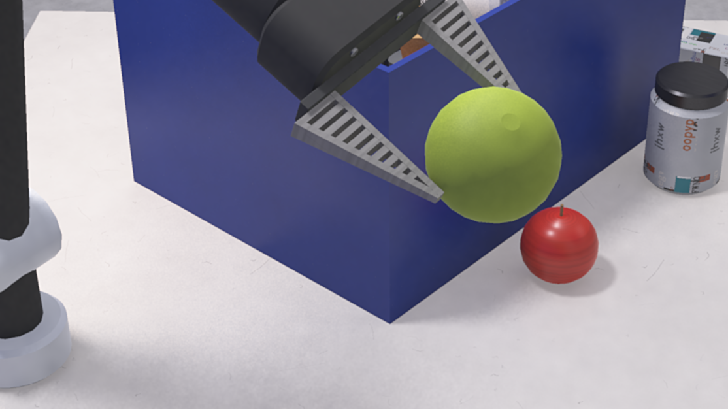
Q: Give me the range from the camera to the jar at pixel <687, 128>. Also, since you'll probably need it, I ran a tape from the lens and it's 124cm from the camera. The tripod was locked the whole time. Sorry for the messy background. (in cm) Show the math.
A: Distance = 124.0 cm (as stated)
No estimate is needed, so the answer is 124.0 cm.
